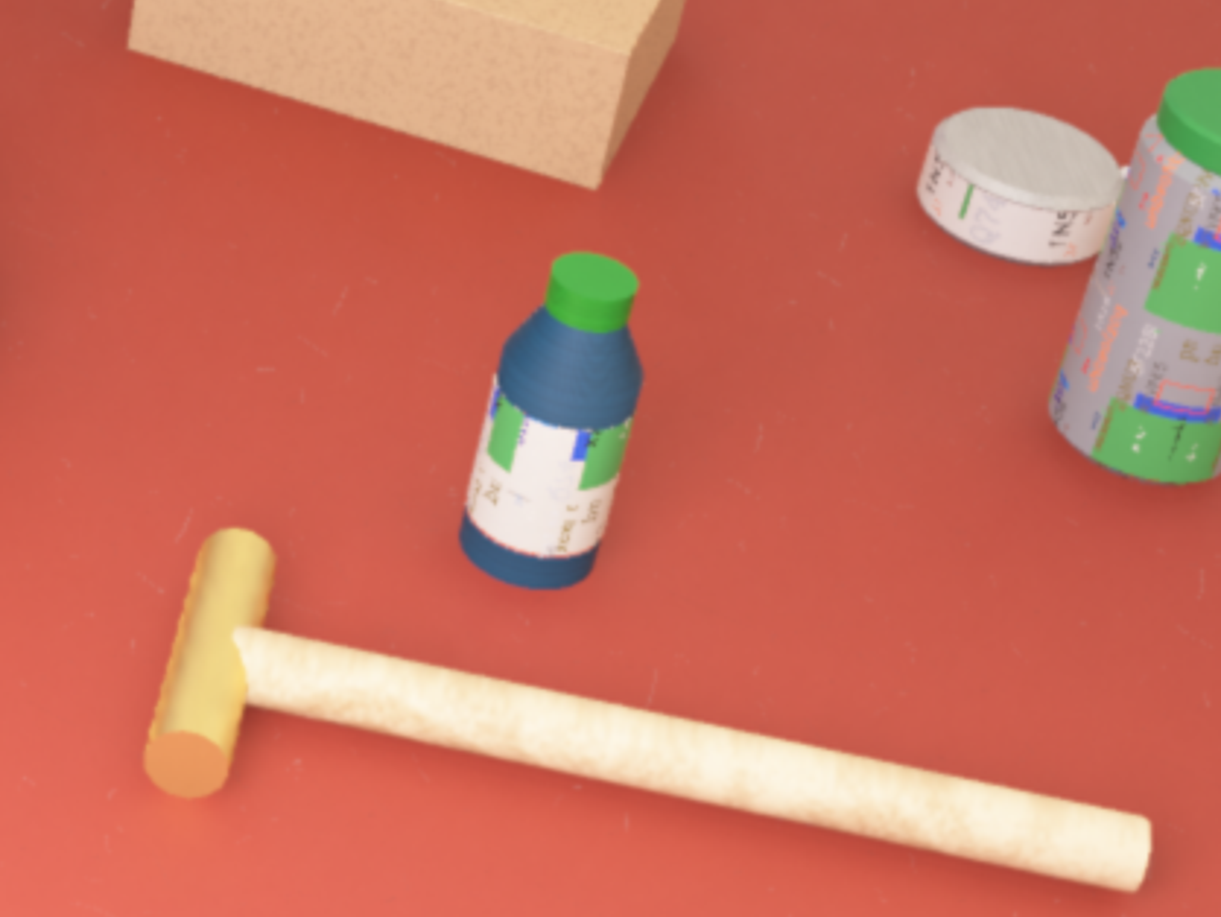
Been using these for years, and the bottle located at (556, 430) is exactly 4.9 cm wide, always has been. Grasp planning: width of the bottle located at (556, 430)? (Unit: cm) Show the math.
True size = 4.9 cm (as stated)
There's nothing to calculate: the width is 4.9 cm.
